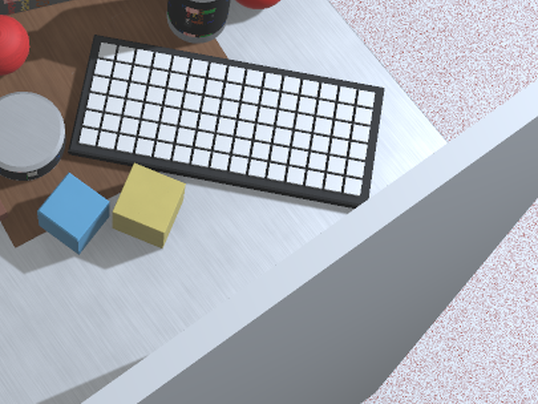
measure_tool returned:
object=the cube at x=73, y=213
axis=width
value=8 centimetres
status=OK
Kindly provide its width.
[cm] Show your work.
Actual size ≈ 8.0 cm (given)
So the width is 8.0 cm.
